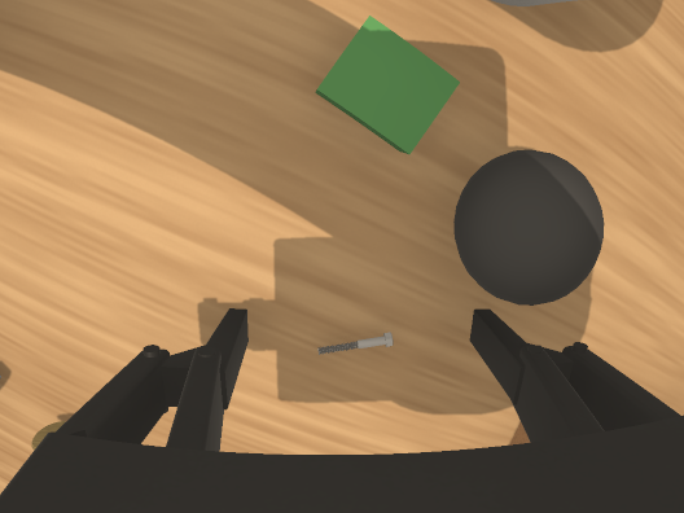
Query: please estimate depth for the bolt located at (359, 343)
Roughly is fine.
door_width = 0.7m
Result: It's roughly 0.15m from the lens.
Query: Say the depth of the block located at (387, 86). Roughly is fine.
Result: Maybe 0.12m.
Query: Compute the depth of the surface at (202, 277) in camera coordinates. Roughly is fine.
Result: Depth: 0.15m.
